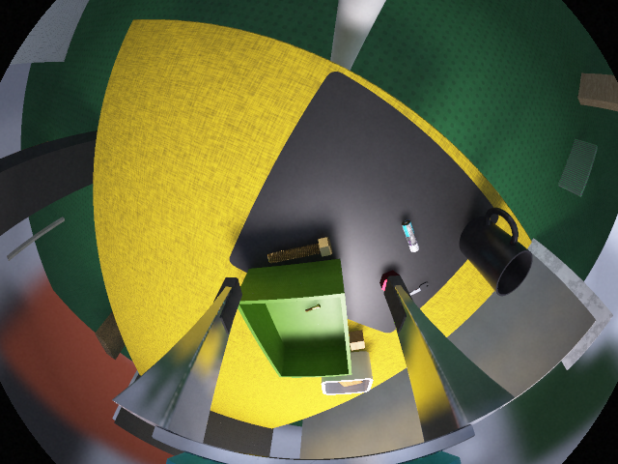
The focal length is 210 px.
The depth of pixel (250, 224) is 30 cm.
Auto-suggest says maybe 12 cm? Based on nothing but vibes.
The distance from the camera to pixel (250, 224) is 30 cm.
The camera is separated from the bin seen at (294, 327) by 40 cm.
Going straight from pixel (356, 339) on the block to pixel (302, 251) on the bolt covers 23 cm.
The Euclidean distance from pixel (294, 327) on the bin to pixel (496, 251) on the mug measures 38 cm.
